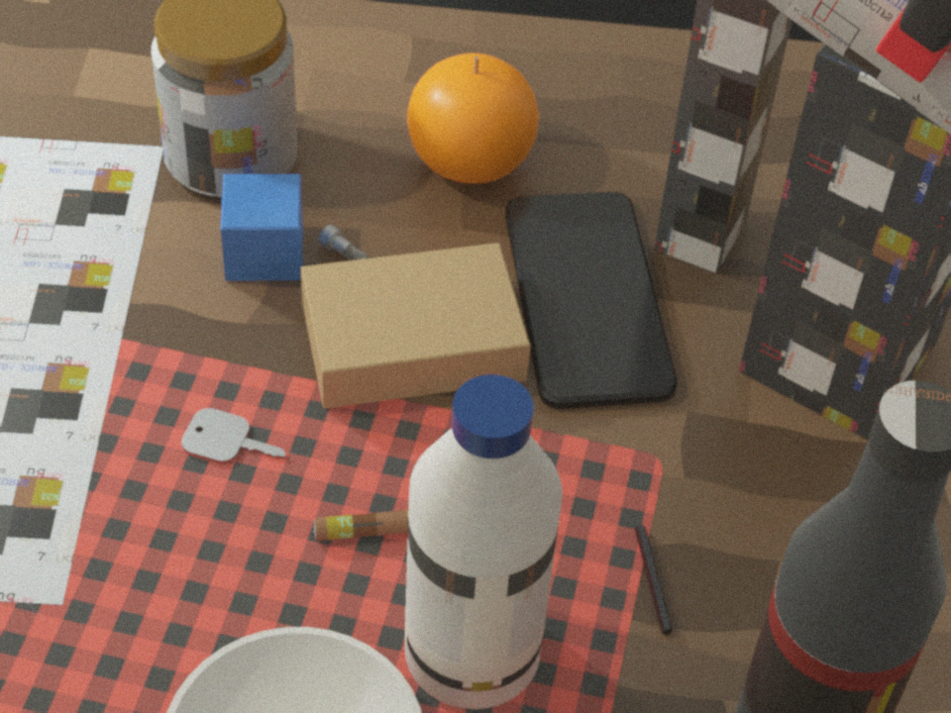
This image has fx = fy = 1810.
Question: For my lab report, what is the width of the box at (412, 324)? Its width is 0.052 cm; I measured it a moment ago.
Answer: I think there's been a mix-up: it looks like 7.4 cm, not 0.052 cm.

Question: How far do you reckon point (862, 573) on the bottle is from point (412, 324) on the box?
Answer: 31.1 cm

